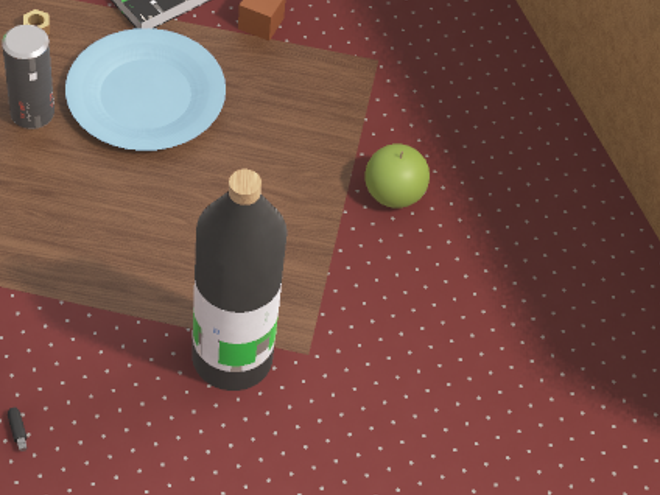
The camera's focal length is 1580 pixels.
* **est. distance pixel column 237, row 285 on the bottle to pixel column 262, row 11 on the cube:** 54 cm
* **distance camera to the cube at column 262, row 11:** 195 cm
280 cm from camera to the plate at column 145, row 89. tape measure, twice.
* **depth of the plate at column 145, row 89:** 280 cm
